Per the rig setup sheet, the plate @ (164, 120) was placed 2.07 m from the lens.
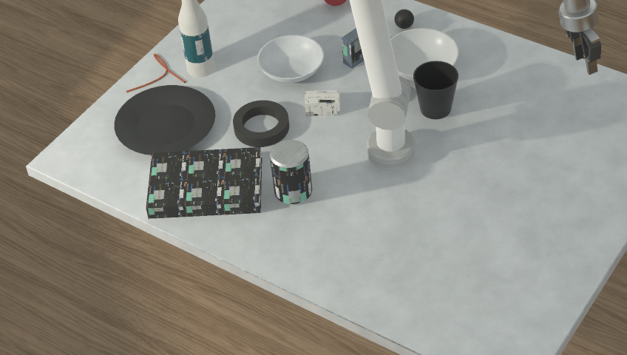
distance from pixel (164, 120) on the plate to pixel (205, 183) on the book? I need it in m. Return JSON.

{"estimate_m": 0.18}

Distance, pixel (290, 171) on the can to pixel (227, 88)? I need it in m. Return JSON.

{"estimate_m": 0.3}

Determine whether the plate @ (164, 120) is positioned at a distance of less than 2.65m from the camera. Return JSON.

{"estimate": true}

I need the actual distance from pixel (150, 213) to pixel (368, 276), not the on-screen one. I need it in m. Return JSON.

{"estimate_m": 0.35}

